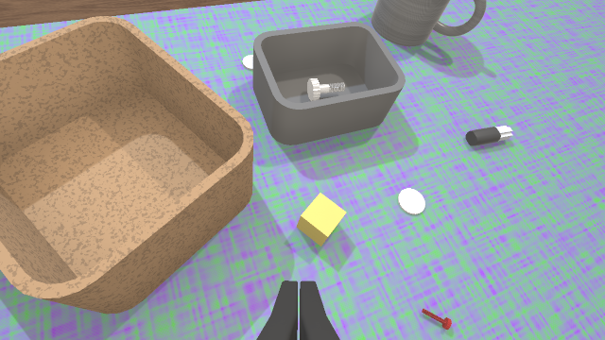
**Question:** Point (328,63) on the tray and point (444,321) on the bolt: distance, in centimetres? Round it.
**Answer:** Approximately 24 cm.

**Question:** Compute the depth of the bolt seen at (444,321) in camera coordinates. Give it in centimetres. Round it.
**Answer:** Approximately 21 cm.

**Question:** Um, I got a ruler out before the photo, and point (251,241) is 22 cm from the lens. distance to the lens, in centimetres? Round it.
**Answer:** 22 cm.

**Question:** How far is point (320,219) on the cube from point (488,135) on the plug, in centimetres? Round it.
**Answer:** Approximately 18 cm.

